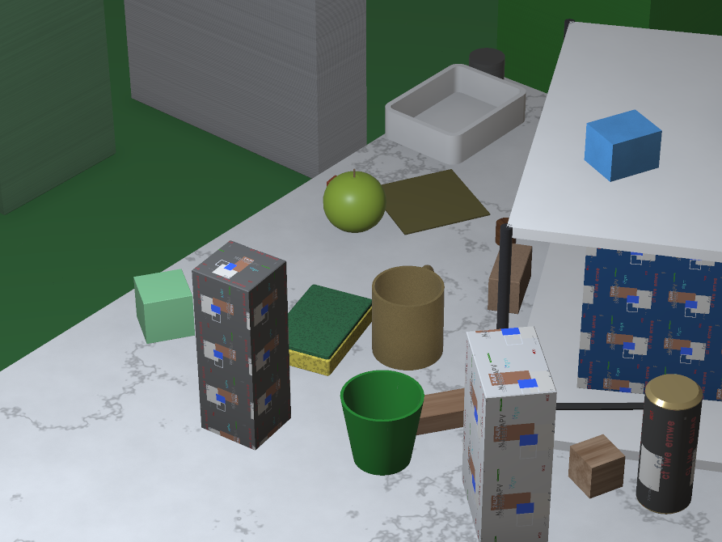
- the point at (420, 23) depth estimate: 418 centimeters
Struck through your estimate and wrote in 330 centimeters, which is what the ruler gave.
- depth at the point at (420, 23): 330 centimeters
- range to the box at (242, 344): 160 centimeters
